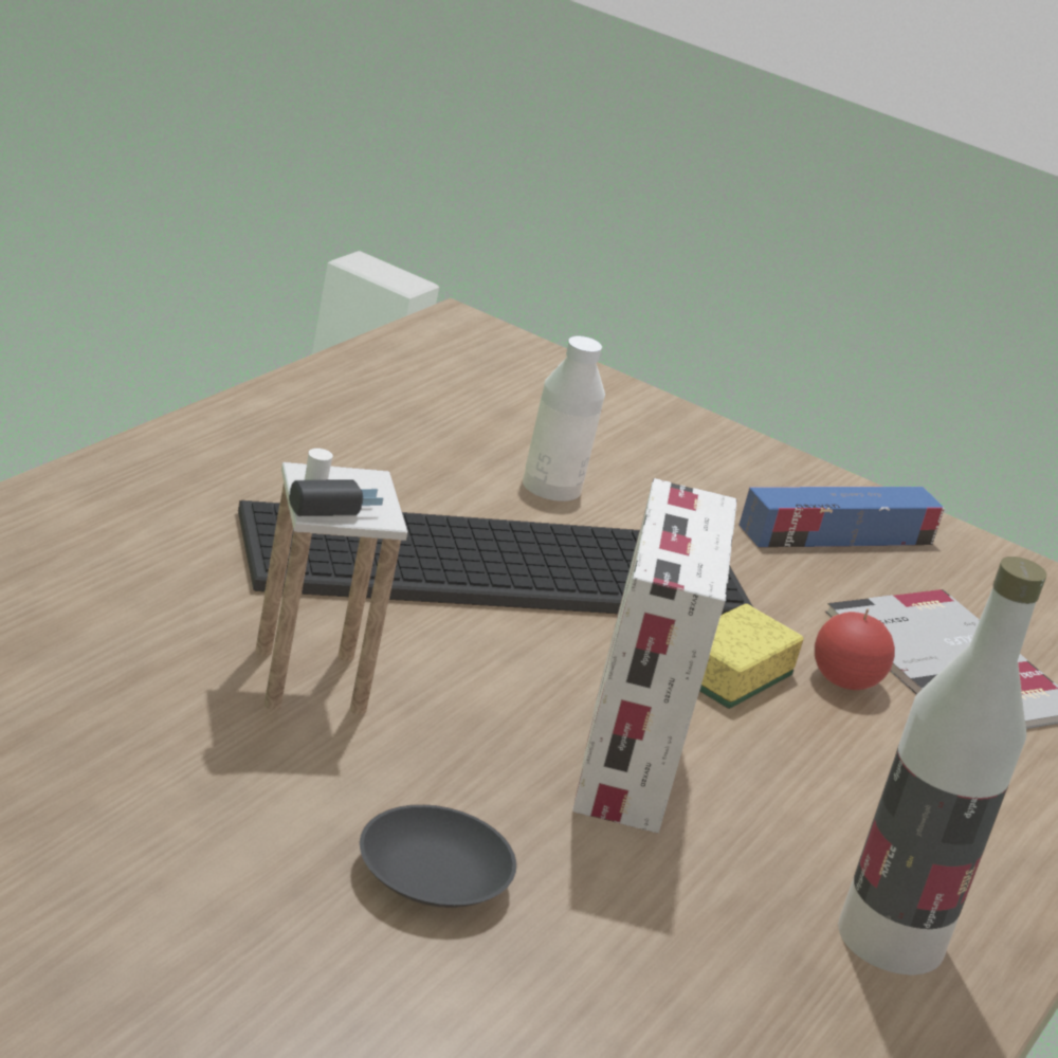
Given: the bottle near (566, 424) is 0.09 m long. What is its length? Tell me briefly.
I'll go with the given 0.09 m.
